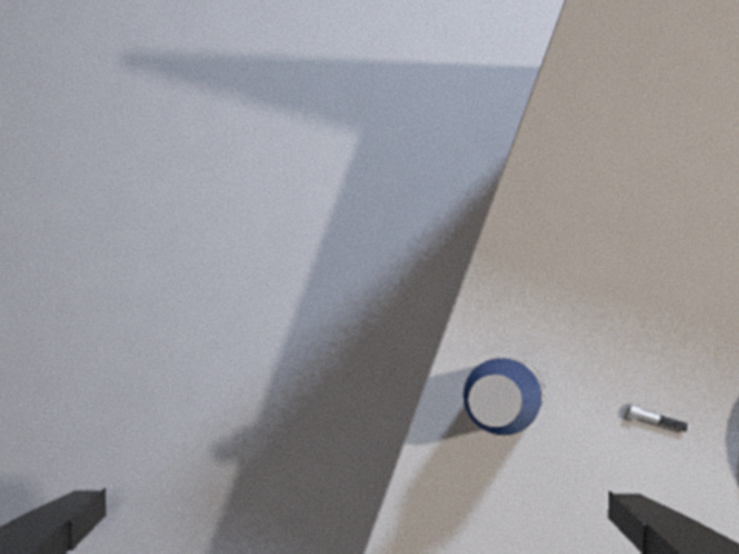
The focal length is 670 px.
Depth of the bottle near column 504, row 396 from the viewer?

396 mm

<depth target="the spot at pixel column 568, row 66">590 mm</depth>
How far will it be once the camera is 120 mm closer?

470 mm

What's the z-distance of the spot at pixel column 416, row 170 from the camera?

1321 mm

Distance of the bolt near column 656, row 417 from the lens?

528 mm

